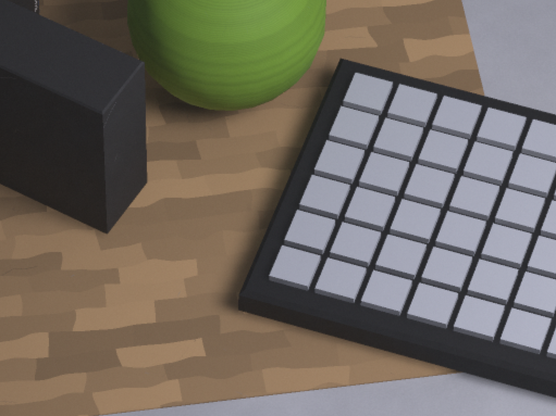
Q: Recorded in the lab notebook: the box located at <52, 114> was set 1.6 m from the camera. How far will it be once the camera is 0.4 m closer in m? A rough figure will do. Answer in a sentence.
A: That comes to 1.2 m.
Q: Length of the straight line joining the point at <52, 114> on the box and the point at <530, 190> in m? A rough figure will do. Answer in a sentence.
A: Measured point to point, the point at <52, 114> on the box and the point at <530, 190> are 0.2 m apart.
